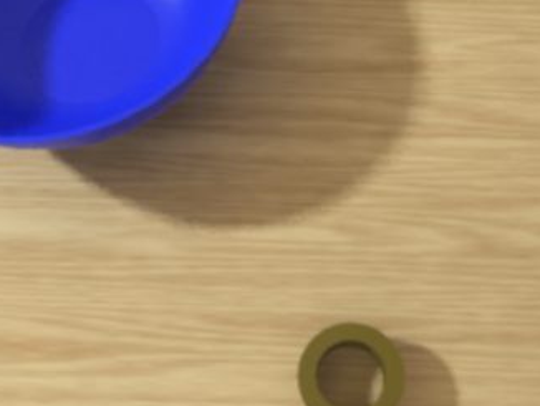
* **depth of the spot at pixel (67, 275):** 320 mm.
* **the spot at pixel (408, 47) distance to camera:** 357 mm.
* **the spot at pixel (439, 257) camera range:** 309 mm.
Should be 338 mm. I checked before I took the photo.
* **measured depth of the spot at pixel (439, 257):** 338 mm.
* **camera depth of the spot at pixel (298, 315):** 332 mm.
